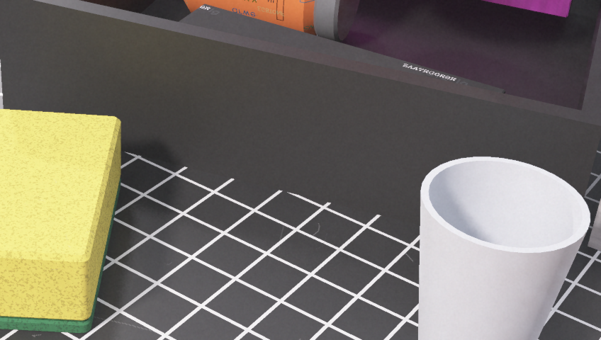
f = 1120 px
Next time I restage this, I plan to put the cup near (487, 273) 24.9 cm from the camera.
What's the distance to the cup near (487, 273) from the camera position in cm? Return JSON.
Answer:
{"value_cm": 41.8}
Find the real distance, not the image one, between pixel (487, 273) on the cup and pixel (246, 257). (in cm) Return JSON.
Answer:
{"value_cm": 13.7}
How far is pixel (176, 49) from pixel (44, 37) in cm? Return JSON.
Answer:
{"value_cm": 7.2}
